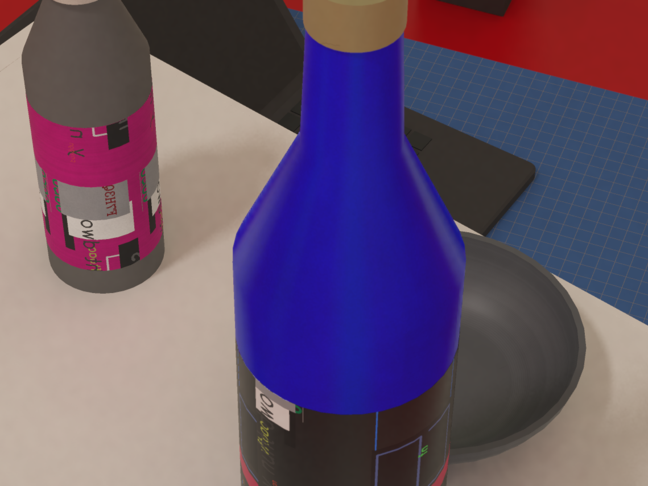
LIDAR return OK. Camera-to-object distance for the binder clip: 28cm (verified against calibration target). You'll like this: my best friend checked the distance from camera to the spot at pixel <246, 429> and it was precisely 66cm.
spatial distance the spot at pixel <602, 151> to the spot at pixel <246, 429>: 89cm
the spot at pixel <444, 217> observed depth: 61cm
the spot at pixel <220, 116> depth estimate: 94cm
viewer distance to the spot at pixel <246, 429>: 66cm
